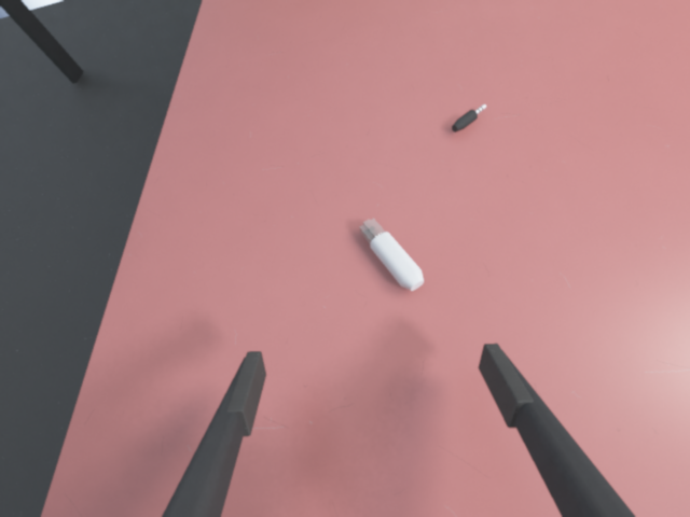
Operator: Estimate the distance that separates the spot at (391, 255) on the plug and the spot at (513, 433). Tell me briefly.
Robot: Just about 0.106 m.
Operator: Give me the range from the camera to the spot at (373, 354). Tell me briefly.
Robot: Maybe 0.172 m.
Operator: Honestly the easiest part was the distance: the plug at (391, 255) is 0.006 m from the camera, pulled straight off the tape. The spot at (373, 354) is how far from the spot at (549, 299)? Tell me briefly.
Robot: Estimated: 0.101 m.
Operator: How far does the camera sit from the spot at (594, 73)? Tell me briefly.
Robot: 0.255 m from the camera.
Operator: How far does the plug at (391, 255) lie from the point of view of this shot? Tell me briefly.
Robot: It looks closer to 0.189 m, so I'd double-check that 0.006 m.
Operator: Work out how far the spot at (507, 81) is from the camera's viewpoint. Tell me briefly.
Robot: The camera is 0.269 m from the spot at (507, 81).
